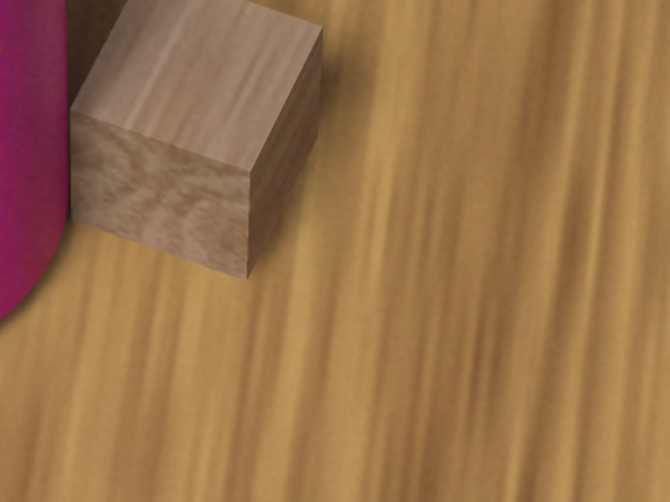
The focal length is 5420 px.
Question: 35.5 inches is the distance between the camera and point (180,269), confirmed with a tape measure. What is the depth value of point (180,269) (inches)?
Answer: 35.5 inches.

